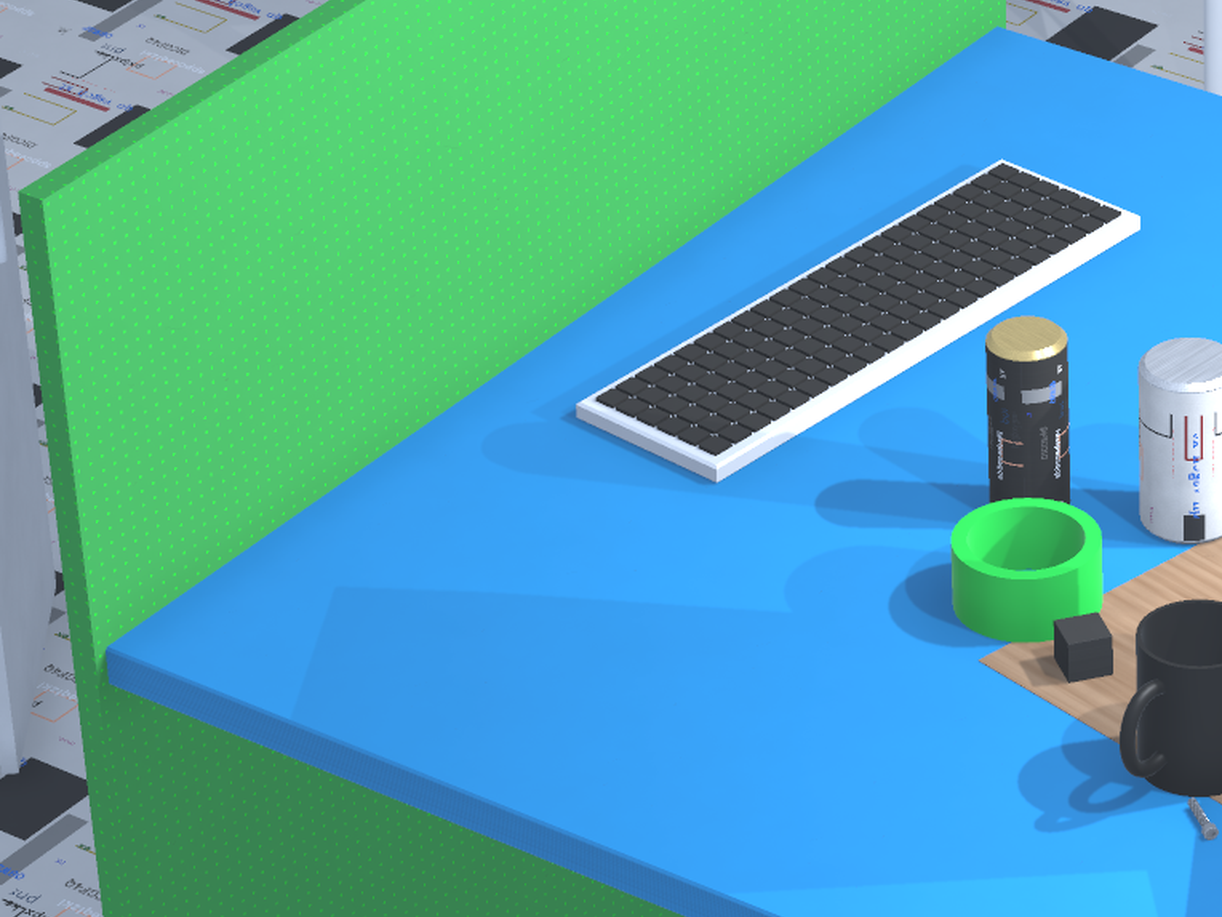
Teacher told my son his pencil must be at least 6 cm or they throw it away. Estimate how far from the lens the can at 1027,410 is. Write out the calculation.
Actual size ≈ 11.9 cm
Opposite edges: (1026, 317), (1029, 496)
Apparent size = √((1029 - 1026)² + (496 - 317)²) = 179 px
Focal length ≈ 6400 px
Depth = focal length · actual size / apparent size = 6400 · 11.9 / 179 = 425.5 cm
